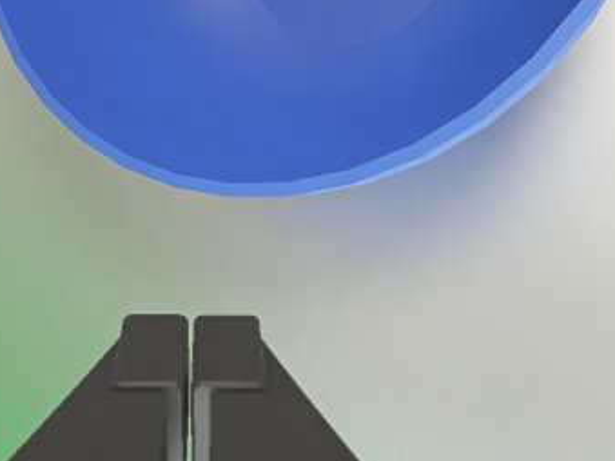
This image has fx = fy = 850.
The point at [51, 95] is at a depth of 7.9 inches.
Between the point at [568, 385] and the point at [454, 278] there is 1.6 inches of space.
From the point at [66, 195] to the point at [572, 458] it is 7 inches.
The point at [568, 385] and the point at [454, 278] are 1.6 inches apart.
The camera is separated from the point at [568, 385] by 9.2 inches.
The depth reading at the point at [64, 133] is 11.4 inches.
